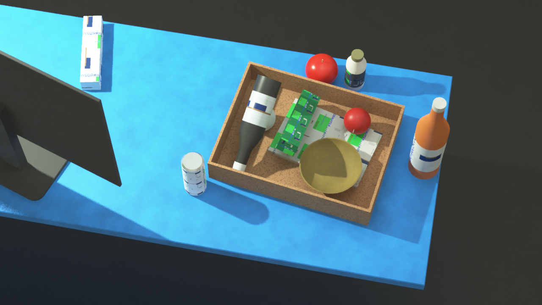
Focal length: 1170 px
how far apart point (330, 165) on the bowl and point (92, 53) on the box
67 cm
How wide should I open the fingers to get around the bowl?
15 cm
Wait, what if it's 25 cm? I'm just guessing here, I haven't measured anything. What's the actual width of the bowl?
15 cm
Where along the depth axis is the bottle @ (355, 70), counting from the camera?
285 cm
